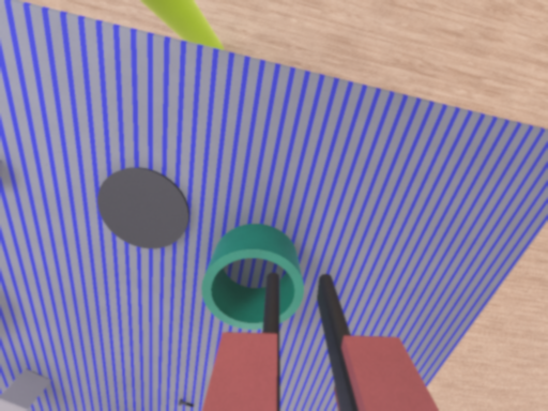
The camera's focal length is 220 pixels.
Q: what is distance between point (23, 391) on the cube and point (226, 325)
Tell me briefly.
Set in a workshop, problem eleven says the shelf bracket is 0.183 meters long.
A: Close to 0.278 meters.
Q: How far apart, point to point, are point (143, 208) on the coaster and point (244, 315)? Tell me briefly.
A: About 0.145 meters, straight-line.
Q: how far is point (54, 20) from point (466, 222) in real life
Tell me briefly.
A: Roughly 0.403 meters.
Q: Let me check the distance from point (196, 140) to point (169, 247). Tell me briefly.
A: Estimated: 0.118 meters.
